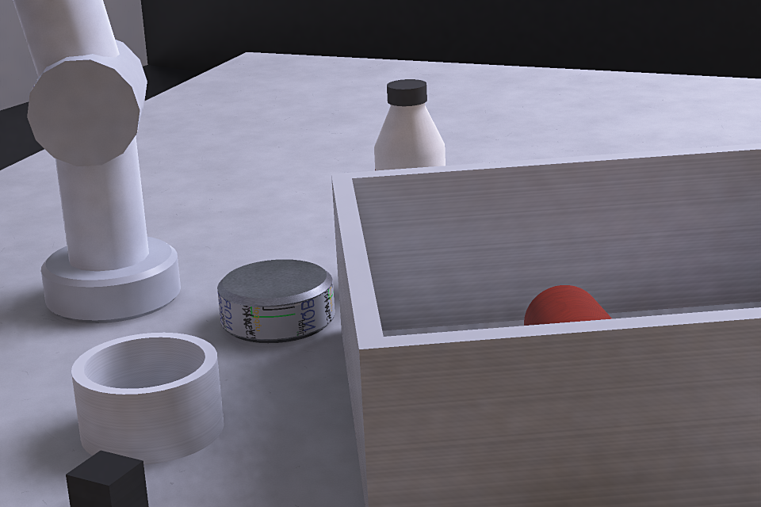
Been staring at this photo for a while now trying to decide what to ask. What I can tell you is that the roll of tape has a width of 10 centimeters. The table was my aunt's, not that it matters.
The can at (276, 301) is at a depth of 119 centimeters.
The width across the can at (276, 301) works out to 9 centimeters.
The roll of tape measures 10 centimeters across.
